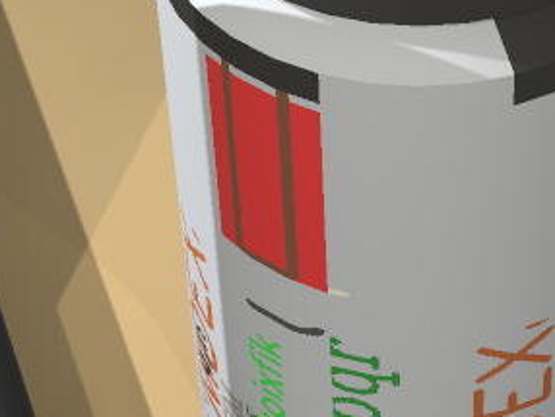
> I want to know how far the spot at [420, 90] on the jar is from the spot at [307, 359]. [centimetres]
Roughly 5.8 centimeters.
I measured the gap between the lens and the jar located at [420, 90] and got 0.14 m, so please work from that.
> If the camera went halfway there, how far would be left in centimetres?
Going by the figure you gave, it's 7 centimeters.
